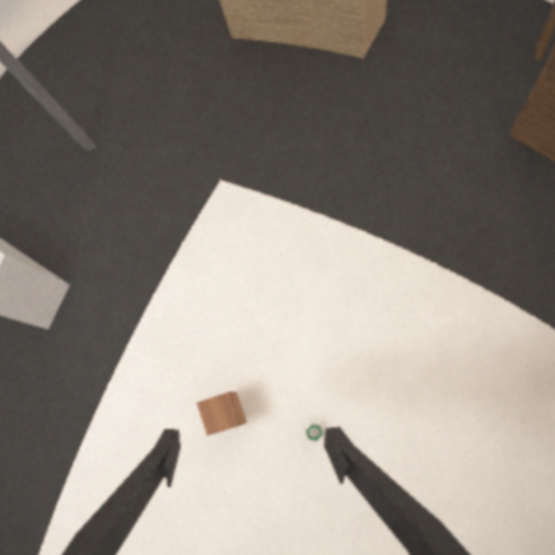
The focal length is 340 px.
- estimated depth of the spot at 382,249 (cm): 30.4
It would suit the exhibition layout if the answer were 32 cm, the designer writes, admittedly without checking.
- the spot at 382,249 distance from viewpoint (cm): 30.4
